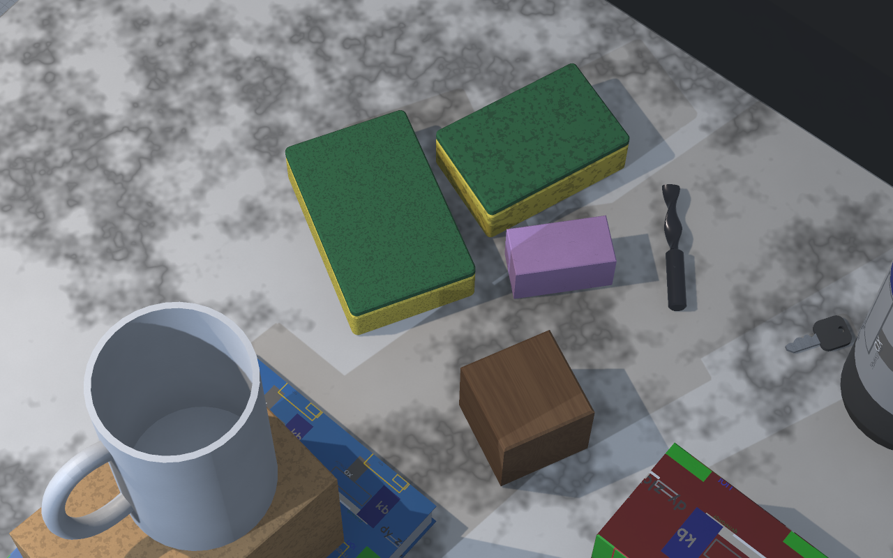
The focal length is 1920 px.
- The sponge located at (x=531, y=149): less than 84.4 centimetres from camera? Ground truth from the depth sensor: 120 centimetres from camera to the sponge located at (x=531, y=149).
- no
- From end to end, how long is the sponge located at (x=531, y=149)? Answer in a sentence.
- Along its longest axis, the sponge located at (x=531, y=149) measures 10.9 centimetres.
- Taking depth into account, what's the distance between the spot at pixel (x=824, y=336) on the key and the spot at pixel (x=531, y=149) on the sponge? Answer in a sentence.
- The vector from the spot at pixel (x=824, y=336) on the key to the spot at pixel (x=531, y=149) on the sponge has a length of 21.5 centimetres.
